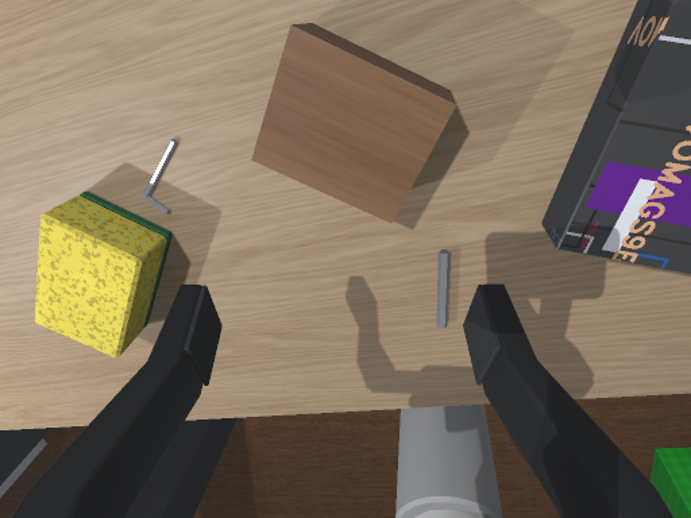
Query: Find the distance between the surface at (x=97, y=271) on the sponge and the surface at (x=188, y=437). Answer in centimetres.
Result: 133.6 centimeters
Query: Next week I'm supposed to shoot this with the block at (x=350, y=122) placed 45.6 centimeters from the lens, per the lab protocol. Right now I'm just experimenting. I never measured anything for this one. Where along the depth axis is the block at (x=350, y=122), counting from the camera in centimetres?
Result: 17.1 centimeters
